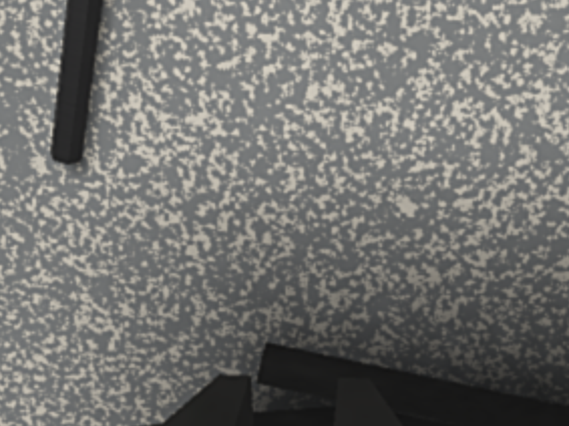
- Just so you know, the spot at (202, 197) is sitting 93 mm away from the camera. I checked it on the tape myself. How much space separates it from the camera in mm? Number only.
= 93
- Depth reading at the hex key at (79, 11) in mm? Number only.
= 83
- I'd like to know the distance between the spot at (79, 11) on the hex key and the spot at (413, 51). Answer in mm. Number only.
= 33
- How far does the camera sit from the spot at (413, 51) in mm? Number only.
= 82
